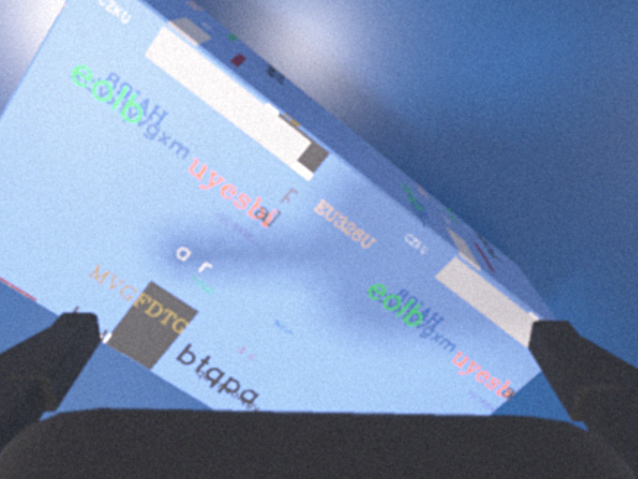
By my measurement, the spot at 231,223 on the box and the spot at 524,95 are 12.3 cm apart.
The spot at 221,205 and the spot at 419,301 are 6.9 cm apart.
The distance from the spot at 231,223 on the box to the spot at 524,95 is 12.3 cm.
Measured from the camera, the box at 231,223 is 16.9 cm away.
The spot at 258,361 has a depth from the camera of 18.9 cm.
